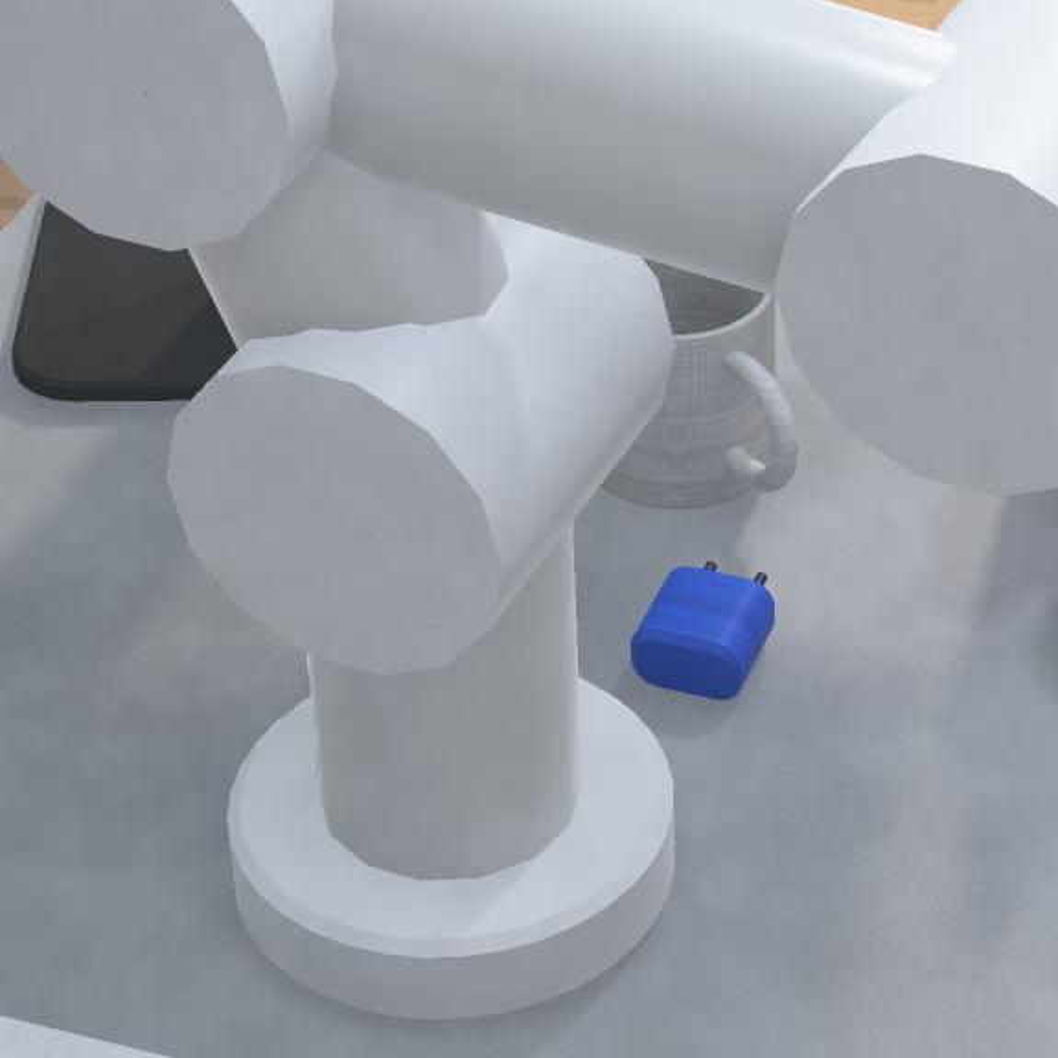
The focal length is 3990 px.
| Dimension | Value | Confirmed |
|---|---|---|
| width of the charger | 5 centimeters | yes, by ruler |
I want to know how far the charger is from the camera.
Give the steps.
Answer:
Real size ≈ 5.0 cm (as stated)
Endpoints: (654, 602), (758, 654)
Apparent size = √((758 − 654)² + (654 − 602)²) = 116 px
Depth = focal length × real size ÷ apparent size = 3990 × 5.0 ÷ 116 = 172.0 cm
